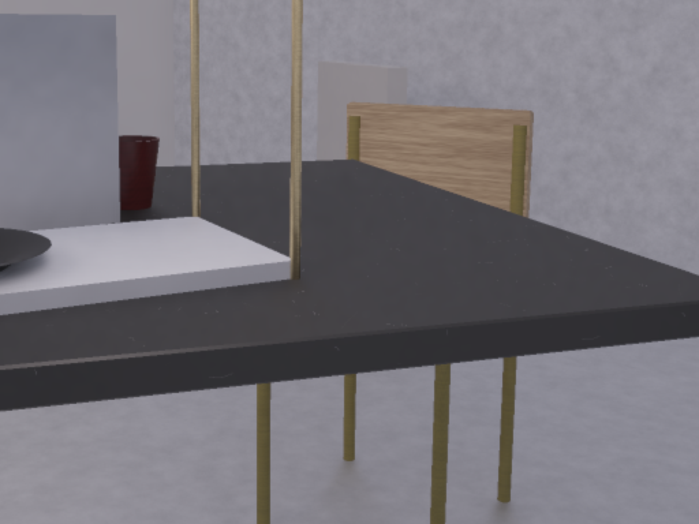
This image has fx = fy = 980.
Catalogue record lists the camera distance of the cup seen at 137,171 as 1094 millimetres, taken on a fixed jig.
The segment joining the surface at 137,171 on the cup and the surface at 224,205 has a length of 115 millimetres.
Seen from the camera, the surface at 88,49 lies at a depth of 975 millimetres.
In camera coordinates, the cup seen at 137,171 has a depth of 1094 millimetres.
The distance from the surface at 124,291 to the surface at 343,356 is 185 millimetres.
